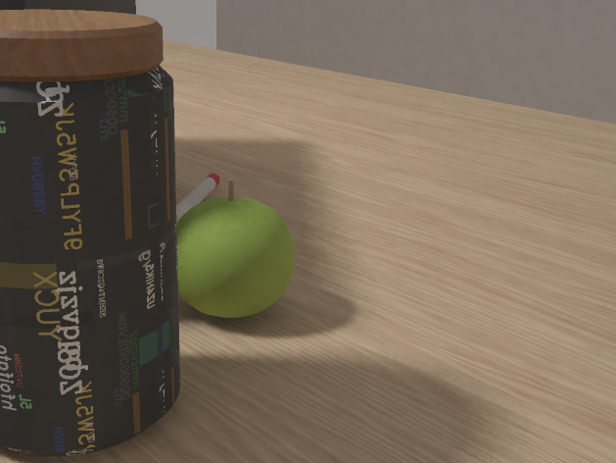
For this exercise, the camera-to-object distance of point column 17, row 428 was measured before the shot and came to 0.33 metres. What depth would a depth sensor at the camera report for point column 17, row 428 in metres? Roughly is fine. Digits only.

0.33

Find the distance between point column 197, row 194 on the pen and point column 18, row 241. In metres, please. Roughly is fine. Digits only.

0.36

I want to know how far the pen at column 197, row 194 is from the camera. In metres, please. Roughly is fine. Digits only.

0.66

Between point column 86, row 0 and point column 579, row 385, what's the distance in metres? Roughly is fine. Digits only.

0.38

